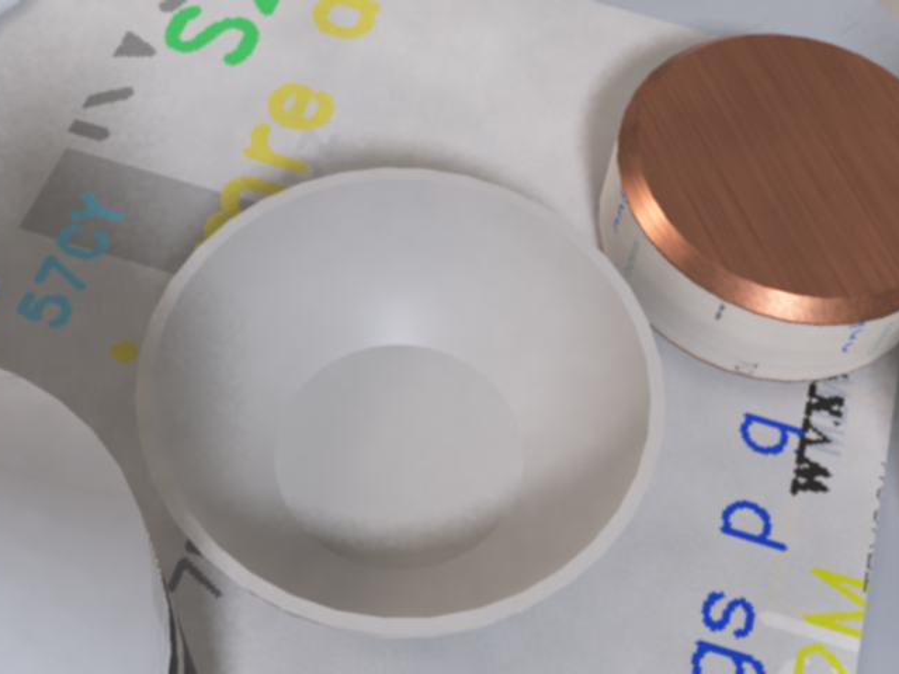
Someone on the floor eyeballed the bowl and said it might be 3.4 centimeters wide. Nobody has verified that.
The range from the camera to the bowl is 29.9 centimeters.
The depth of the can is 30 centimeters.
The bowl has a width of 10.4 centimeters.
